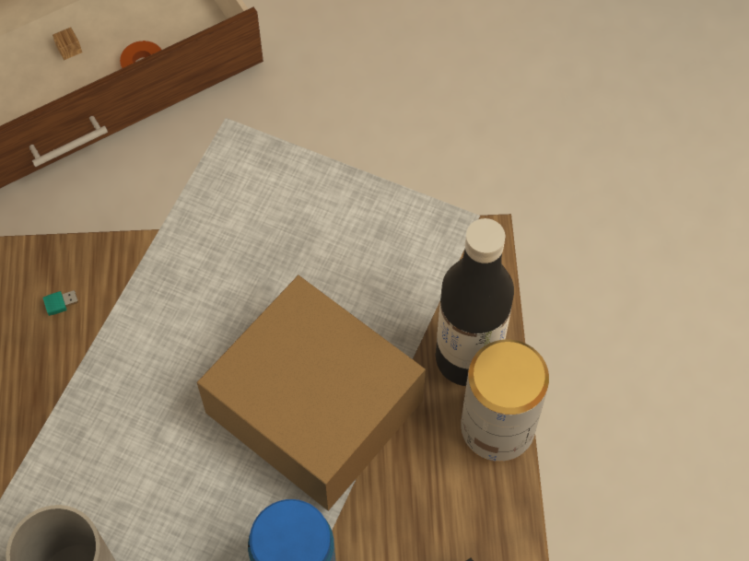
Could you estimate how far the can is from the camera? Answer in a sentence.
Along the camera's viewing axis, the can is 1.138 meters out.
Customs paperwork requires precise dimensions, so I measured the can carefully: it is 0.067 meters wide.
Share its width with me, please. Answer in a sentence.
The true width of the can is 0.067 meters.
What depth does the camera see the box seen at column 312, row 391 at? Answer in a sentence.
The distance from the camera to the box seen at column 312, row 391 is 1.259 meters.
